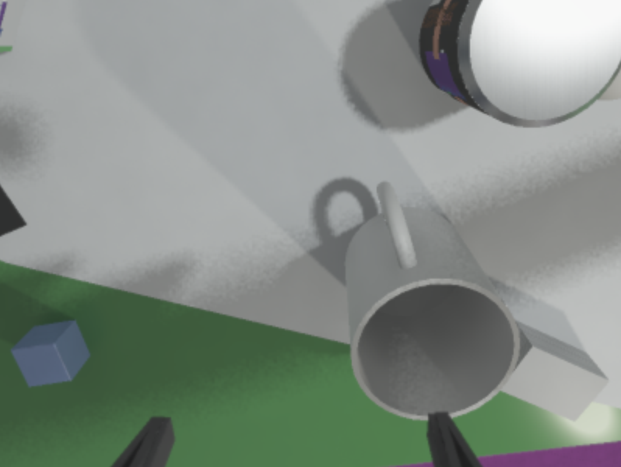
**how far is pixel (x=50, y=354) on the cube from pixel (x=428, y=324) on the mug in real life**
approx. 274 mm

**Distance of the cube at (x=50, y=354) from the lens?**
approx. 367 mm

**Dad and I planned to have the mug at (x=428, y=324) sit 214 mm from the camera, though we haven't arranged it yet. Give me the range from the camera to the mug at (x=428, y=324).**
approx. 360 mm

